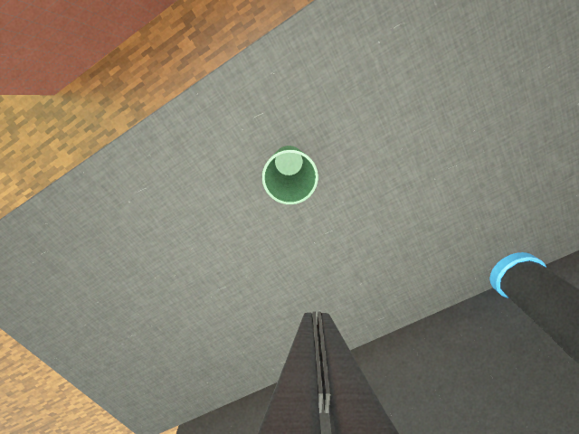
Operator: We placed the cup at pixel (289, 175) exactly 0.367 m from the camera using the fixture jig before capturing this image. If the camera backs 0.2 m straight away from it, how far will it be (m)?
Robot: It works out to 0.567 m.
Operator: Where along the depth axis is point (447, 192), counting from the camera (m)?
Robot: 0.385 m.
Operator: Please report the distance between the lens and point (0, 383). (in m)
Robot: The camera is 1.28 m from point (0, 383).
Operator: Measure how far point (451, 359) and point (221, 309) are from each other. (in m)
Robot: 0.379 m
